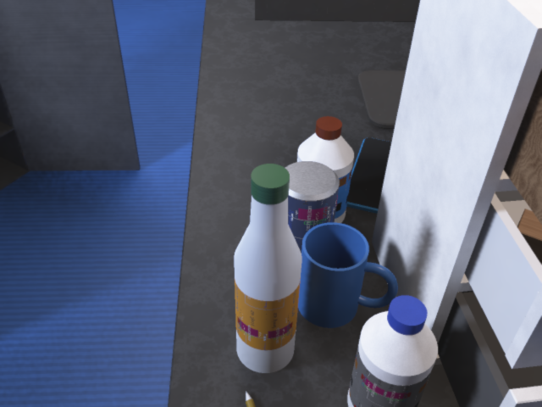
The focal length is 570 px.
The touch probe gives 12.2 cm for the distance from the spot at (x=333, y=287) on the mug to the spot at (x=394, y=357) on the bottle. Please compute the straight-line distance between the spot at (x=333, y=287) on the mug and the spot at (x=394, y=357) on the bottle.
12.2 cm
